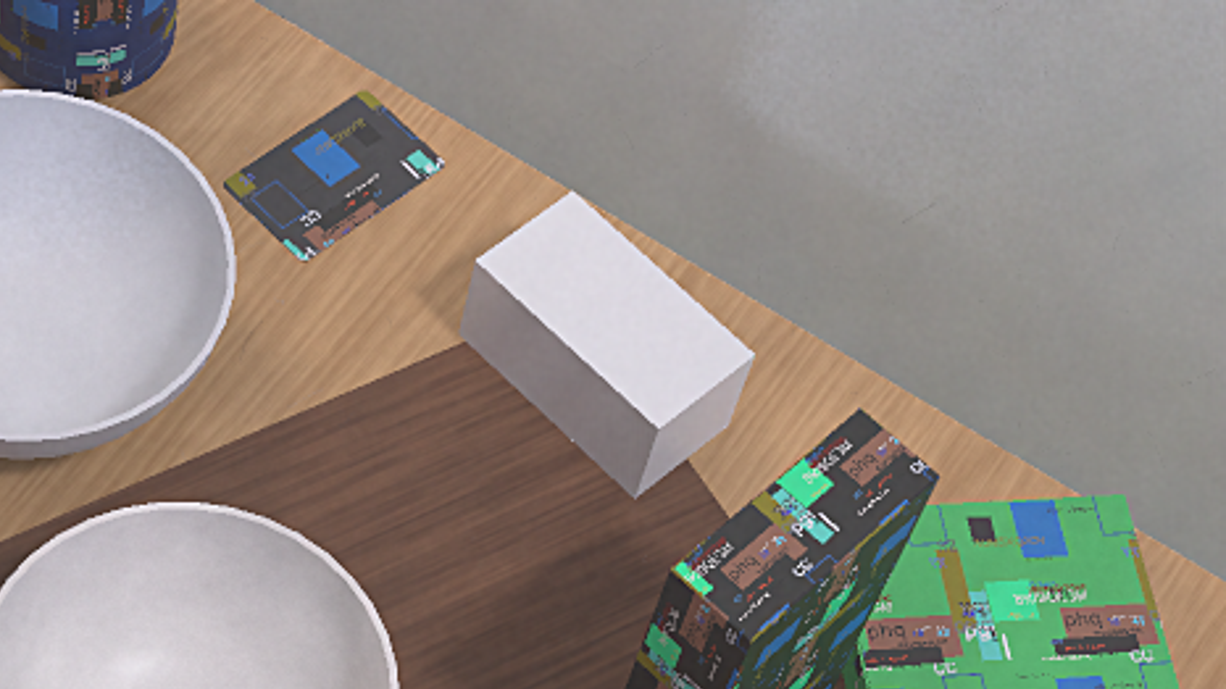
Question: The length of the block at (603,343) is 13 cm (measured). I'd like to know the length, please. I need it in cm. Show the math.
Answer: Physical span ≈ 13.0 cm (your figure)
So the length is 13.0 cm.
